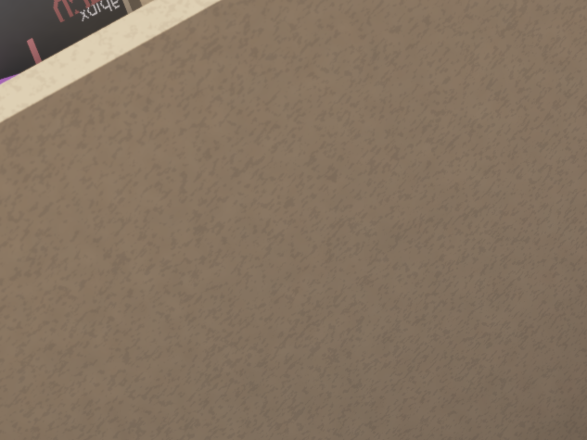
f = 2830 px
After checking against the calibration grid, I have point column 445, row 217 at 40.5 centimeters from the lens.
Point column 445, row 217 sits 40.5 centimeters from the camera.
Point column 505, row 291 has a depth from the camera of 43.2 centimeters.
